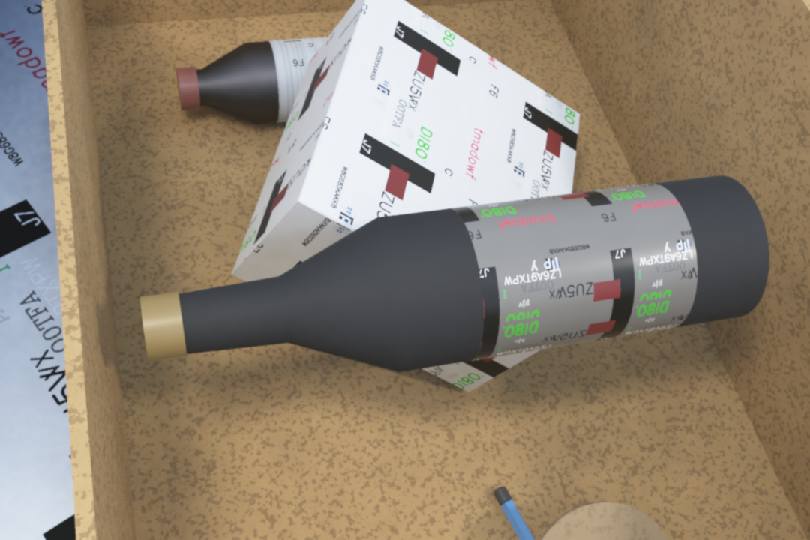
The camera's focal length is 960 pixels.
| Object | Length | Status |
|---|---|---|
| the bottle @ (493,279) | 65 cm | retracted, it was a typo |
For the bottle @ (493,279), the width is 7.4 cm.
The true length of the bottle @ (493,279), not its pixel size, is 30.1 cm.
